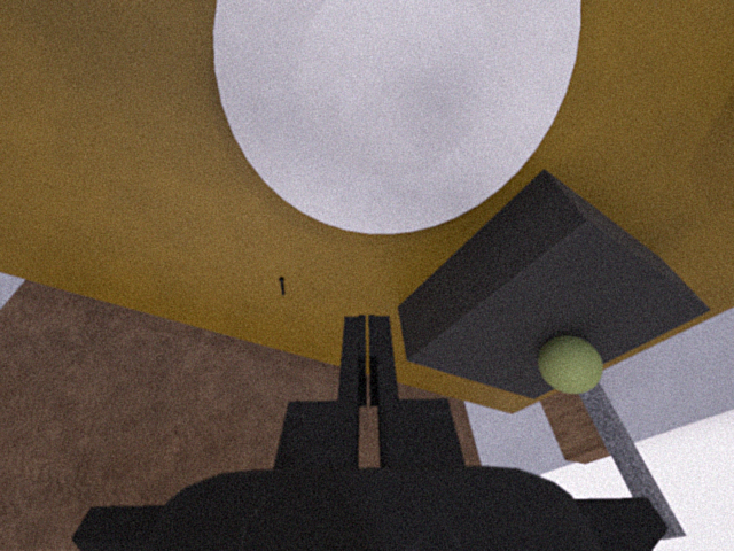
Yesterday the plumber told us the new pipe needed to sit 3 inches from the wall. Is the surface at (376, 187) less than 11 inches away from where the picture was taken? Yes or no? No
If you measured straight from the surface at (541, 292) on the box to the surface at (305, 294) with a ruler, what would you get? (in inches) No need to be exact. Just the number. 11
